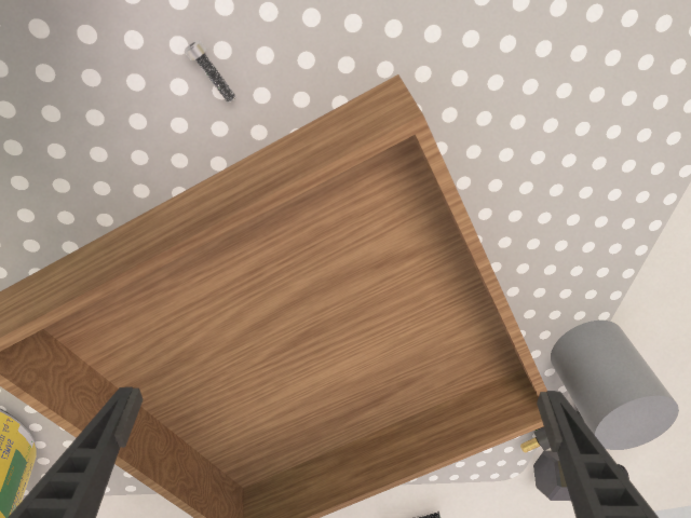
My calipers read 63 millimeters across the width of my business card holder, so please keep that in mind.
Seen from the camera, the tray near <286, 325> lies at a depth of 258 millimeters.
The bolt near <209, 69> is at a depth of 185 millimeters.
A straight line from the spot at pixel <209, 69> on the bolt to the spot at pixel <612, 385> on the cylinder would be 215 millimeters long.
